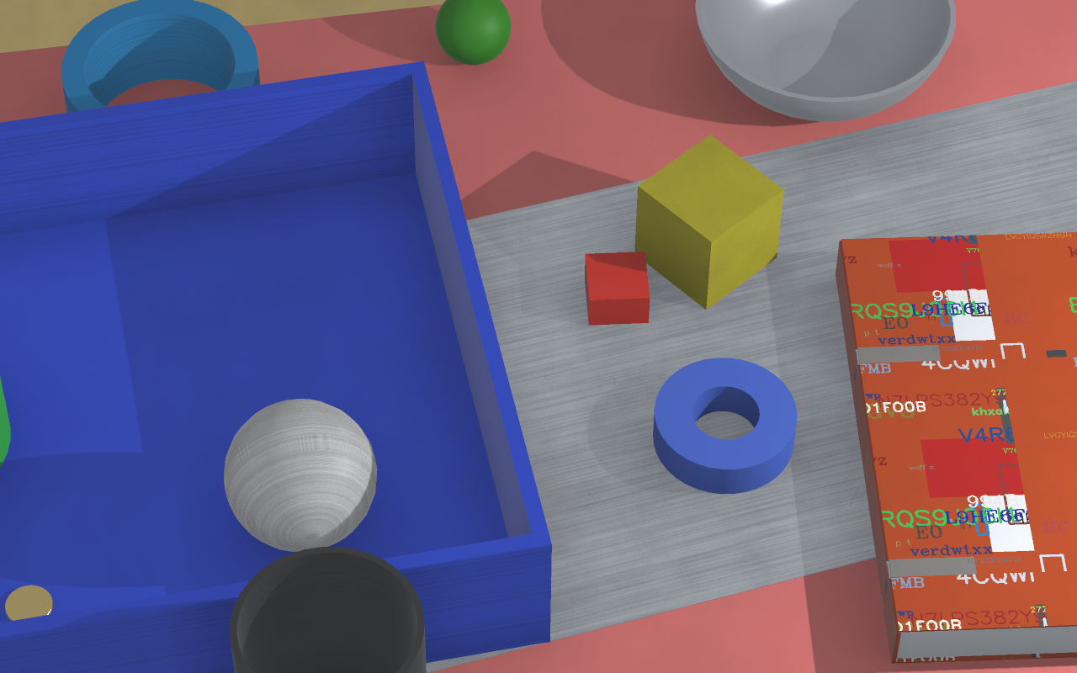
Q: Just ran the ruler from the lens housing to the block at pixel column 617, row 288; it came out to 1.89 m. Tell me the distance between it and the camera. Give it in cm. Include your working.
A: Distance from the camera ≈ 189.0 cm (as stated)
Answer: 189.0 cm
